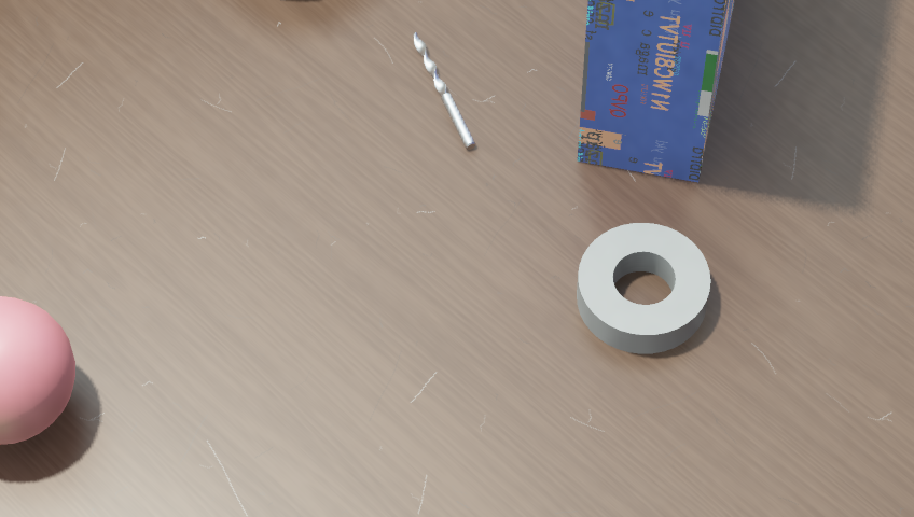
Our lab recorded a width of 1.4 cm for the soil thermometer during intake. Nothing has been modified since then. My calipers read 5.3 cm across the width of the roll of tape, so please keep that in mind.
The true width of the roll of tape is 5.3 cm.
